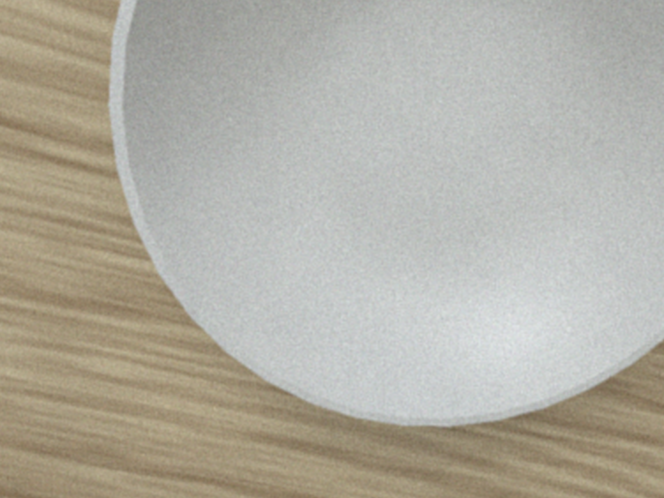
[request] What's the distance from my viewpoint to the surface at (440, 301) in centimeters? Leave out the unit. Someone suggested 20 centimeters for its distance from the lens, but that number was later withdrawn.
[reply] 18.3
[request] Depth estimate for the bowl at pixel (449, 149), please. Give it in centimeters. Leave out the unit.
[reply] 17
